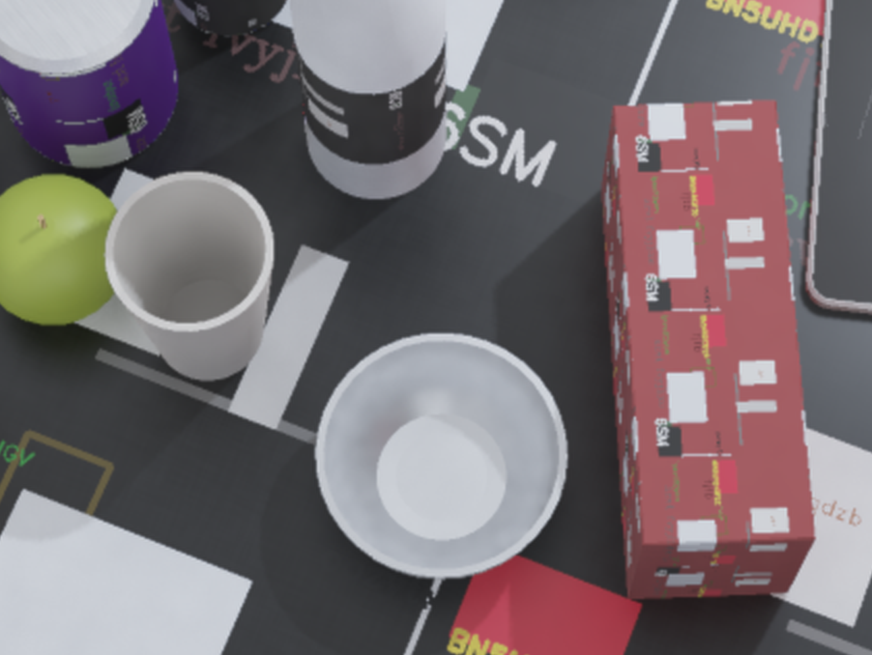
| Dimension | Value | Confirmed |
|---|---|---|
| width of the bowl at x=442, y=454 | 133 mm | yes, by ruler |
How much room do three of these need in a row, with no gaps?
399 mm
